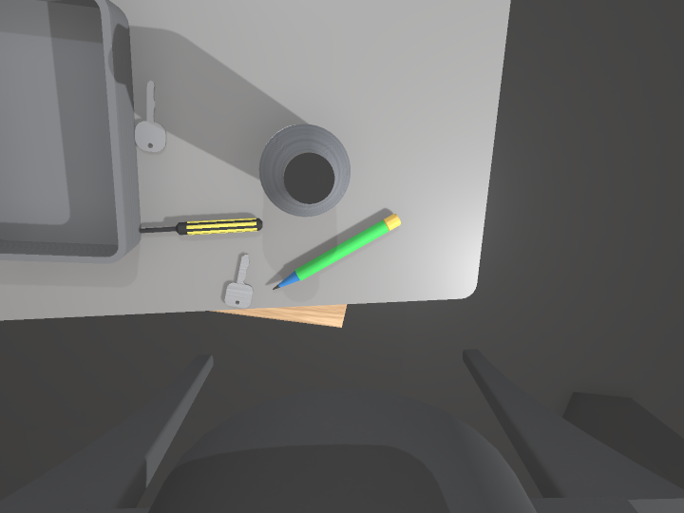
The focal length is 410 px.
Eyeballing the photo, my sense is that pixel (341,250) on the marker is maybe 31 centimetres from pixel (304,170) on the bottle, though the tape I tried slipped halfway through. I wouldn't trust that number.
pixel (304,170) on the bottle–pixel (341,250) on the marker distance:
14.8 centimetres.
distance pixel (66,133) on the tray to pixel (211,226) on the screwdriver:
13.1 centimetres.
